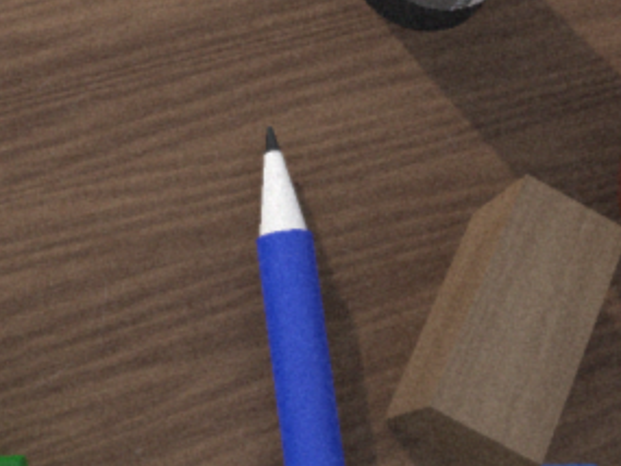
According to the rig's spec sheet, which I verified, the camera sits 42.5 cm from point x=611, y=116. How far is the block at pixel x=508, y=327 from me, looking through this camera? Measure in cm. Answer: 33.2 cm.
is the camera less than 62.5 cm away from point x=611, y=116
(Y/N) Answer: Y.
